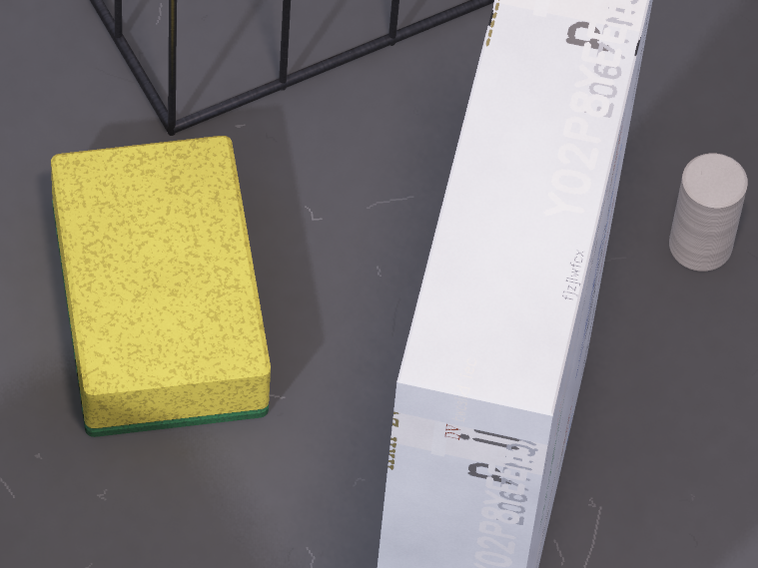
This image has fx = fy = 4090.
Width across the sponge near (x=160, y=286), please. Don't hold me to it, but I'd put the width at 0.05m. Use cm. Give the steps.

Depth ≈ 162.2 cm
Edges: (66, 299), (253, 272)
Apparent size = √((253 - 66)² + (299 - 272)²) = 189 px
True size = depth · apparent size / focal length = 162.2 · 189 / 4090 = 7.5 cm
